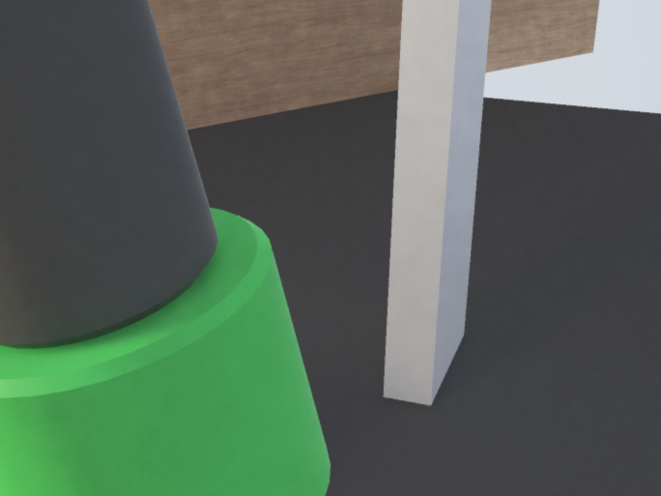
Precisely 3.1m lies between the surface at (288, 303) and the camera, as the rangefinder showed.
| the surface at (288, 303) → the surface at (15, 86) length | 2.895m. |
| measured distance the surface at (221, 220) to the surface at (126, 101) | 0.058m. |
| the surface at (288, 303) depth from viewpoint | 3.1m. |
